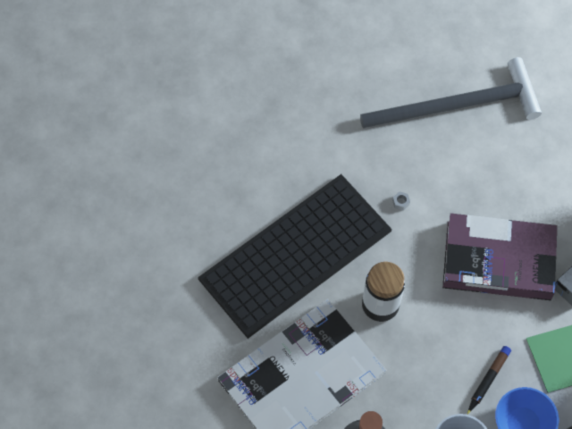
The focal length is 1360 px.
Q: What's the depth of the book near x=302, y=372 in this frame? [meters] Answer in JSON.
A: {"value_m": 2.12}
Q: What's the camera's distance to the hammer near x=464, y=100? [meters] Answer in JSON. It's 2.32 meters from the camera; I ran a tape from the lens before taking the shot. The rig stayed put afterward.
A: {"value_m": 2.32}
